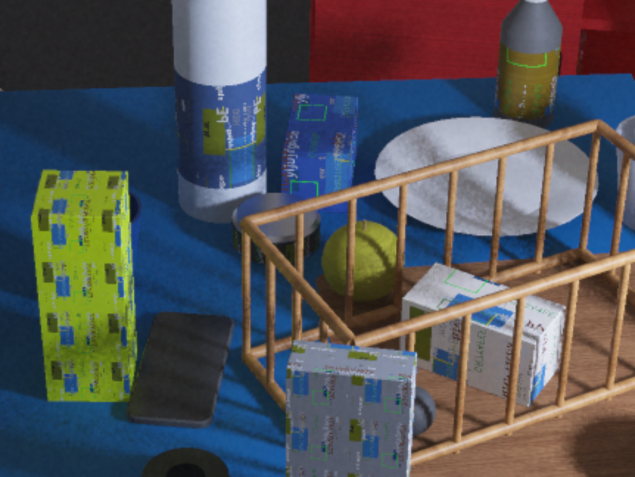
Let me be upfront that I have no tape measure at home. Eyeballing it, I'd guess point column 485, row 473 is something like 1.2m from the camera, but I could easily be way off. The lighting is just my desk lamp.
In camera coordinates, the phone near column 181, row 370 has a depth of 1.6m.
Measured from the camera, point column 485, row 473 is 1.5m away.
